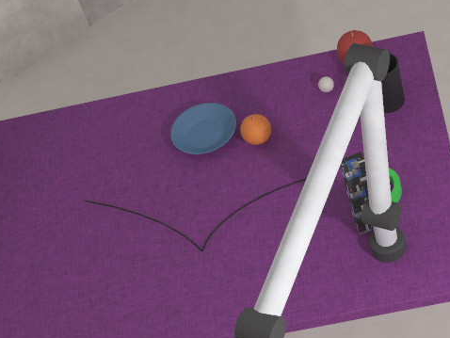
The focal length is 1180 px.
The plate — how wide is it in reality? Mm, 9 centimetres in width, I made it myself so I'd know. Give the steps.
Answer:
Real size = 9.0 cm (your figure)
Answer: 9.0 cm
